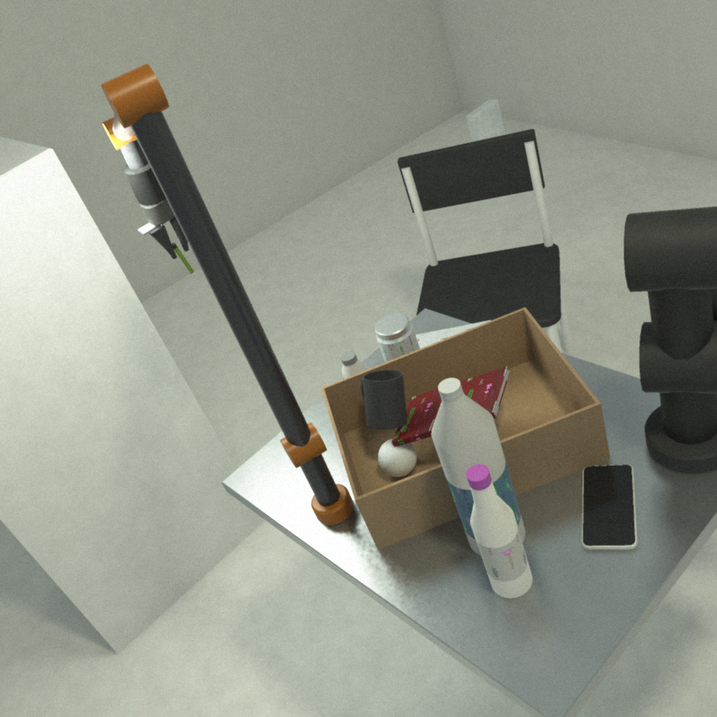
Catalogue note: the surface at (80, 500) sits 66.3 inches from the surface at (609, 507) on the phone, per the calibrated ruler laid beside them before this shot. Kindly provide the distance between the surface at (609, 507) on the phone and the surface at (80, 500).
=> 66.3 inches
